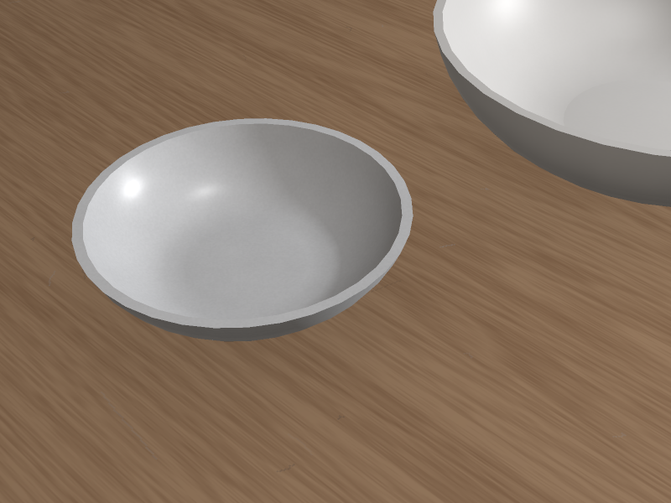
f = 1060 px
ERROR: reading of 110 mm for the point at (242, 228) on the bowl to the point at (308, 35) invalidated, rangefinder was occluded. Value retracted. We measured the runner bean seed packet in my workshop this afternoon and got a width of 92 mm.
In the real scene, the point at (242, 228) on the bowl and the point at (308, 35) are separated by 128 mm, point to point.
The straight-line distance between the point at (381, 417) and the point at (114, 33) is 228 mm.
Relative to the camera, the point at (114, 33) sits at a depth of 424 mm.
